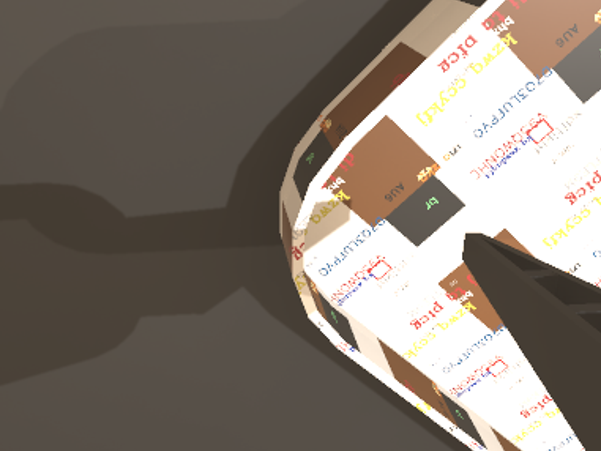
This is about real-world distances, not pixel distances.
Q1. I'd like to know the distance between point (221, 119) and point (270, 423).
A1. Roughly 0.104m.

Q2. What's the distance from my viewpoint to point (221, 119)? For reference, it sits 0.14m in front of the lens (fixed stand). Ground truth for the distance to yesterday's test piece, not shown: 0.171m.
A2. It's 0.14m away.

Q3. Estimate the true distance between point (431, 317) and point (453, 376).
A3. I get 0.023m.

